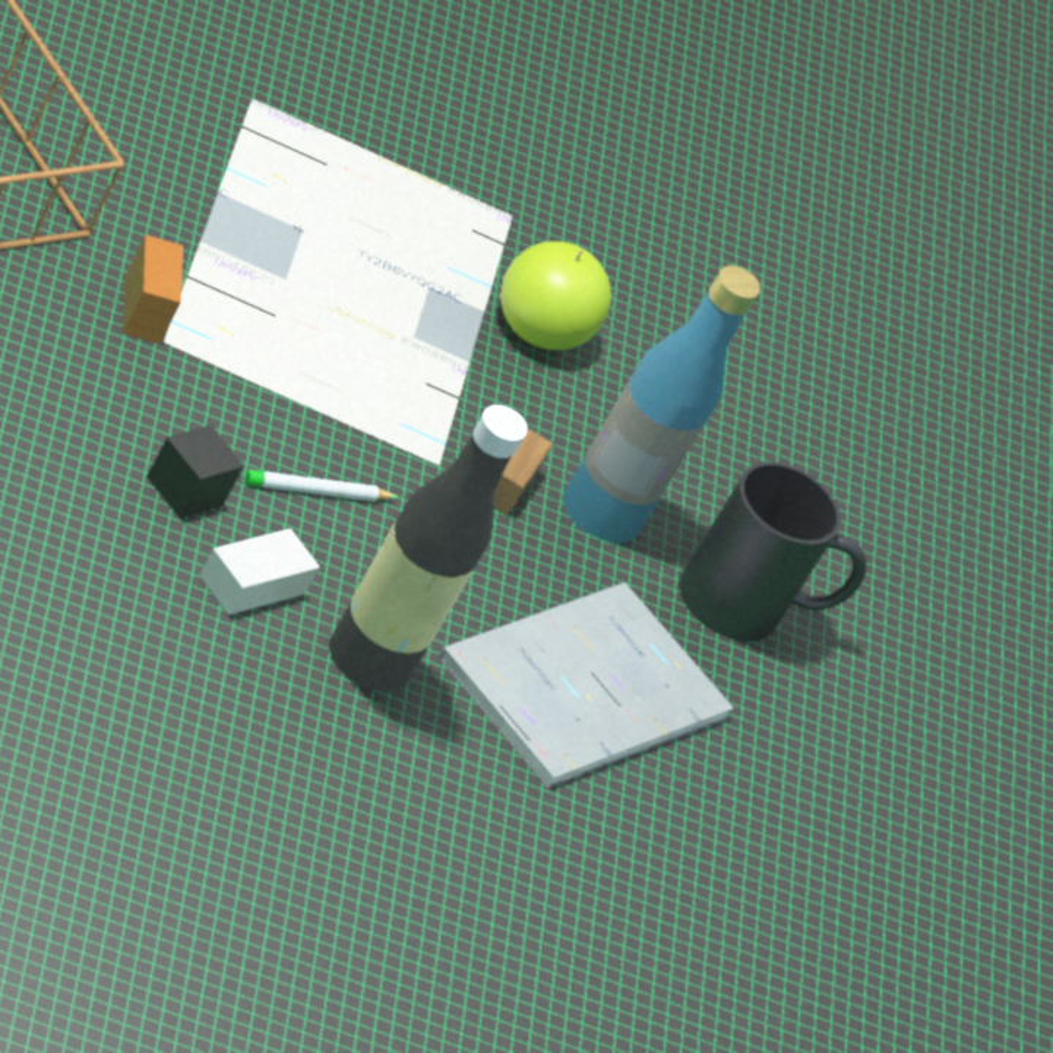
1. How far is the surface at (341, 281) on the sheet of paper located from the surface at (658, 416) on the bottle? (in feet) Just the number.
1
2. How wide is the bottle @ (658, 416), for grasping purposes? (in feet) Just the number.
0.2
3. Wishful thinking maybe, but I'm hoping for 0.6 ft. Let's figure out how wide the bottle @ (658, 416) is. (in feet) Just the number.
0.2
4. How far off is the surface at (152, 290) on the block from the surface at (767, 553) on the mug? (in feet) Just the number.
1.5
